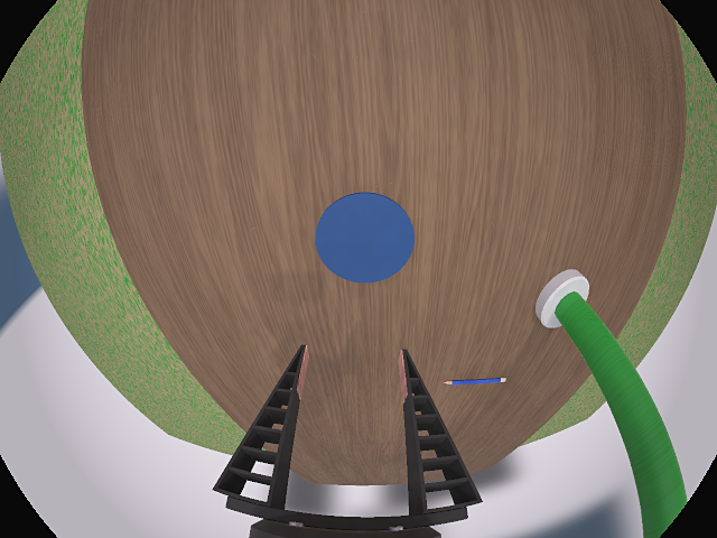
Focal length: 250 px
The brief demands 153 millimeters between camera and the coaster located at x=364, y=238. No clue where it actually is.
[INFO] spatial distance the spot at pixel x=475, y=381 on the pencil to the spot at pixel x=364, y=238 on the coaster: 316 millimeters
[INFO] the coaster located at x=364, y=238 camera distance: 233 millimeters
